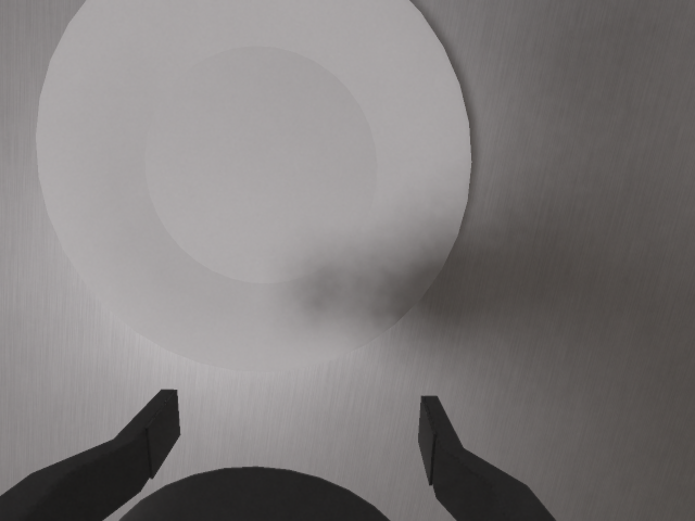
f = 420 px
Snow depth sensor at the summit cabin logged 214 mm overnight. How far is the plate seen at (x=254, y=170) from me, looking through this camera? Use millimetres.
275 mm
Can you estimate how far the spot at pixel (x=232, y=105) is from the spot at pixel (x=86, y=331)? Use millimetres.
191 mm
